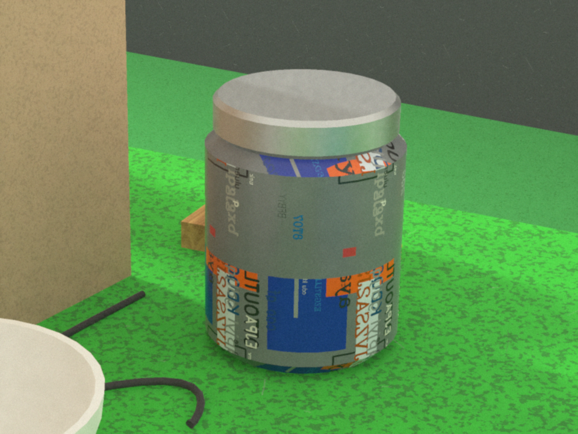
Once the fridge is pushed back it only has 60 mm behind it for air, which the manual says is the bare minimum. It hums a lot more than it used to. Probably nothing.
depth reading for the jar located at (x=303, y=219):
540 mm
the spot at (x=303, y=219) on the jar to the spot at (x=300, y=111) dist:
40 mm
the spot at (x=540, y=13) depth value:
3667 mm
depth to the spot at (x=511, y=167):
3479 mm
